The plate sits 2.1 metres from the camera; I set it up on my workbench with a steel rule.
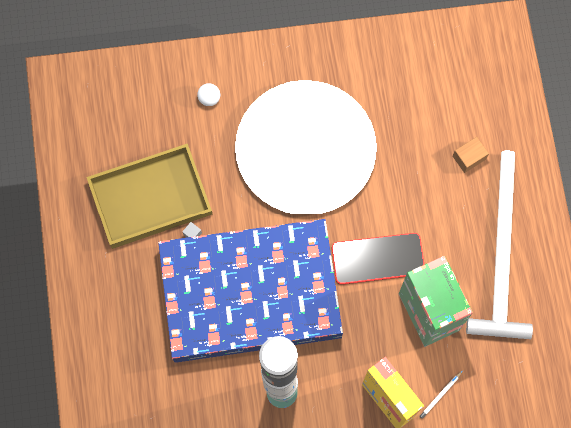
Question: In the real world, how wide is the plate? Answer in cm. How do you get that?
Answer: Depth ≈ 210.0 cm (given)
Endpoints: (257, 98), (355, 196)
Apparent span = √((355 - 257)² + (196 - 98)²) = 139 px
Focal length ≈ 1210 px
Physical span = depth × apparent span / focal length = 210.0 × 139 / 1210 = 24.1 cm
